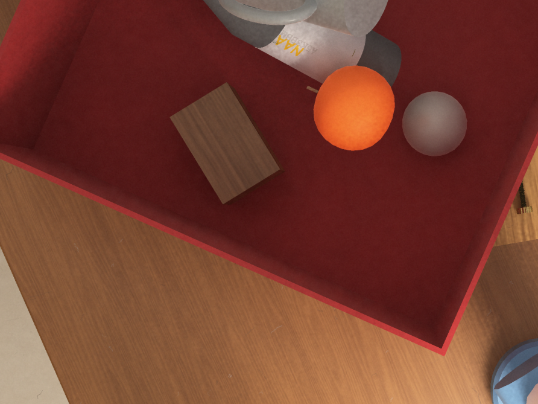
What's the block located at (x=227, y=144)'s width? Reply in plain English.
Somewhere near 0.06 meters.
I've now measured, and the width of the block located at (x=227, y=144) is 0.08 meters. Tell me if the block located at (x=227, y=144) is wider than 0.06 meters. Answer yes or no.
Yes
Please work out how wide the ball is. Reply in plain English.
0.07 meters
